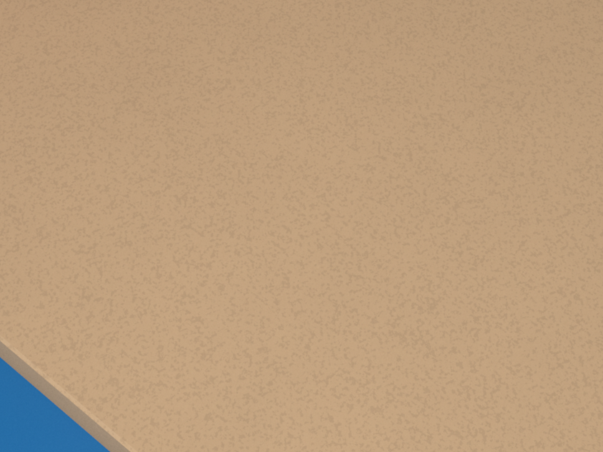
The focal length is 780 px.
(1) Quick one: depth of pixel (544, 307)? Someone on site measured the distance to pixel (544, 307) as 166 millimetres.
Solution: 166 millimetres
